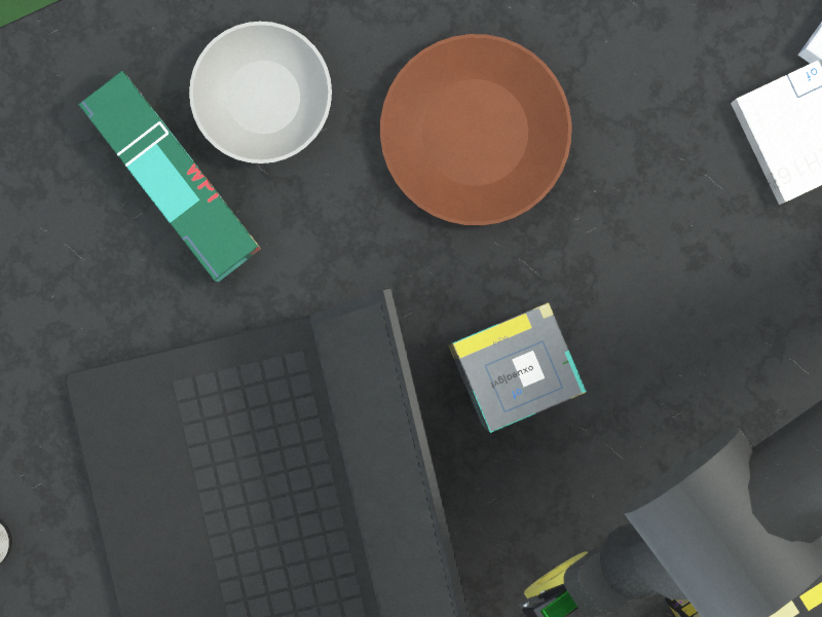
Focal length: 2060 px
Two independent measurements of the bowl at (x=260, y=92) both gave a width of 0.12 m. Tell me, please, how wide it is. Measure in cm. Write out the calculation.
Actual size ~ 12.0 cm (as stated)
No estimate is needed, so the answer is 12.0 cm.
